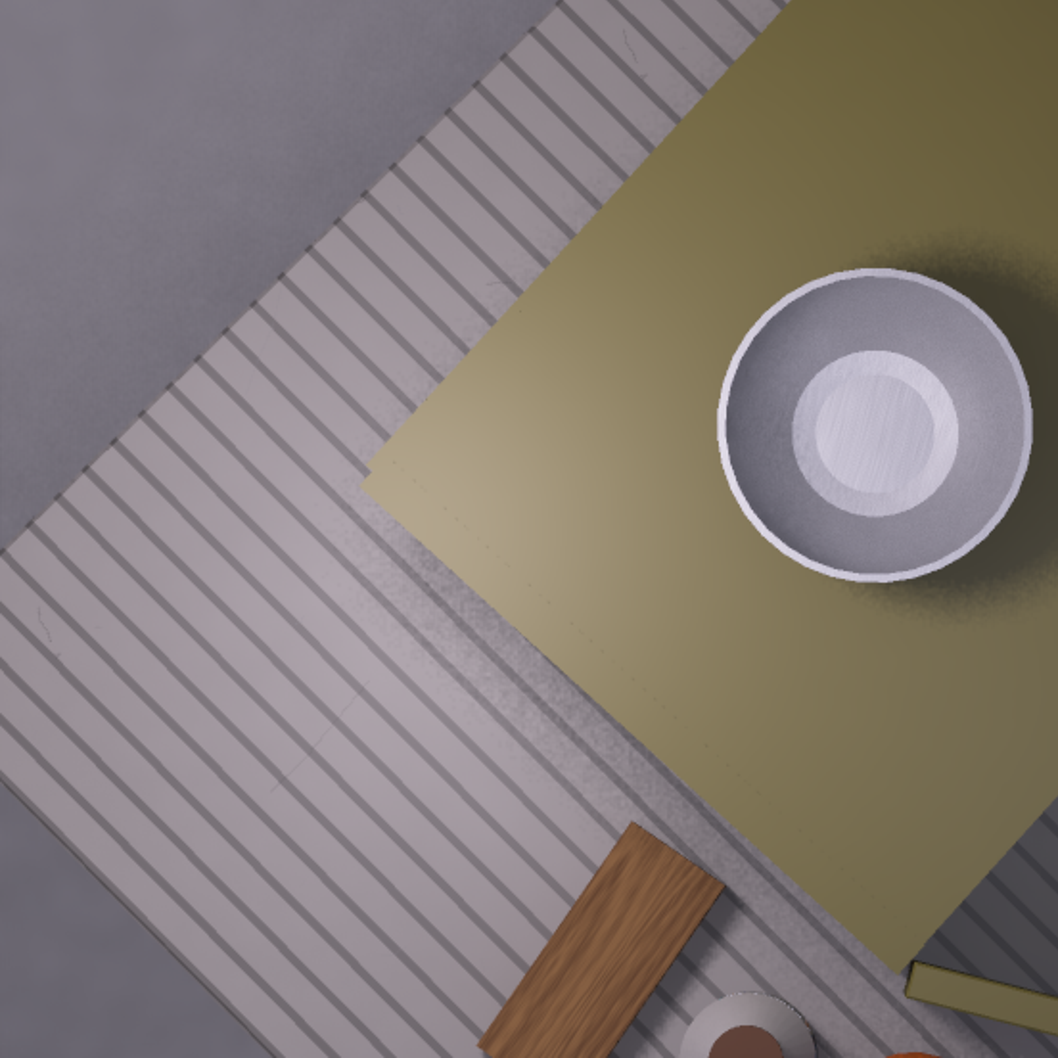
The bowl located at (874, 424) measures 0.12 metres across.
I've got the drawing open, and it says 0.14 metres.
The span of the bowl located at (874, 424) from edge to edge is 0.14 metres.
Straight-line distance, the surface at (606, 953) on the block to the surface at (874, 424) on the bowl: 0.38 metres.
